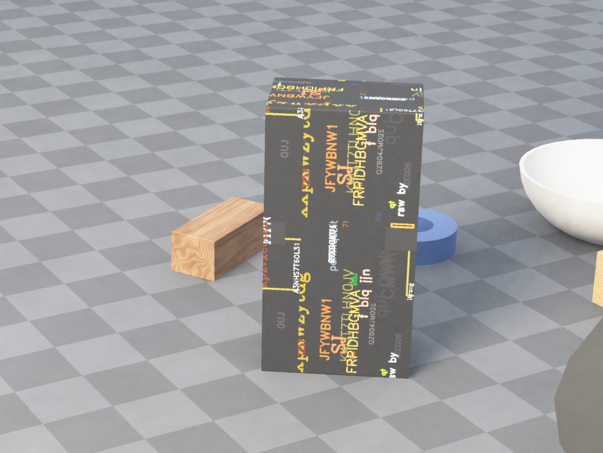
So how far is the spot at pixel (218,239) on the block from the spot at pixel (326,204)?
~18 cm

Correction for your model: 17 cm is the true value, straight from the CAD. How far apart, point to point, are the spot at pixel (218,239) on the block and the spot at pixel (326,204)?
17 cm

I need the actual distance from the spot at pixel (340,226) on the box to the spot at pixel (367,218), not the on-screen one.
It comes to 1.6 cm.

